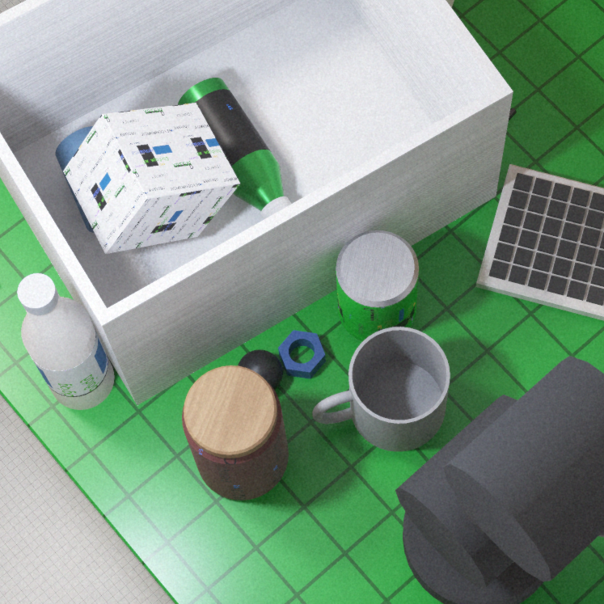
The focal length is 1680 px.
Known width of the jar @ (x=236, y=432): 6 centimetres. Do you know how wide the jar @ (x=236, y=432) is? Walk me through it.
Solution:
Real size ≈ 6.0 cm (from the question)
So the width is 6.0 cm.
